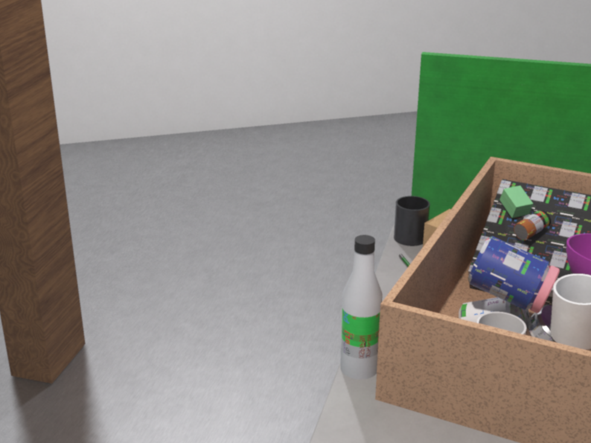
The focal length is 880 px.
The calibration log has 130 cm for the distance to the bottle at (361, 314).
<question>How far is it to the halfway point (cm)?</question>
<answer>65</answer>
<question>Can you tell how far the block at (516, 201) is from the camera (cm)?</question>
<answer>157.6</answer>
